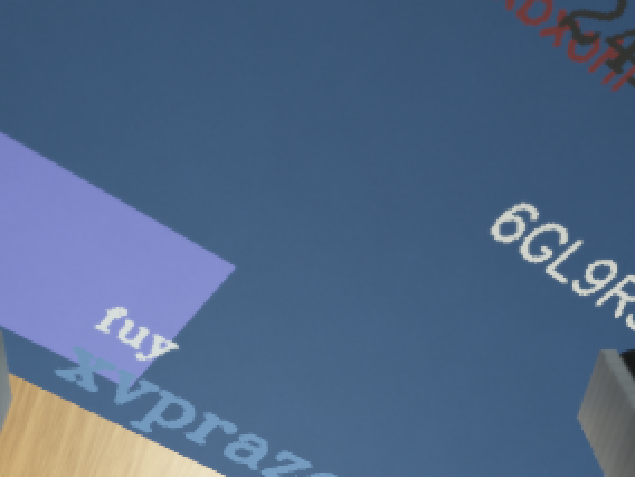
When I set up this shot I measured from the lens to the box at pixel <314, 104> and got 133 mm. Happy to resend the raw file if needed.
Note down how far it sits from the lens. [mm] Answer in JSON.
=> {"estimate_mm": 133}
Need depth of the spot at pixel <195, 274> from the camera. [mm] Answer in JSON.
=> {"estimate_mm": 152}
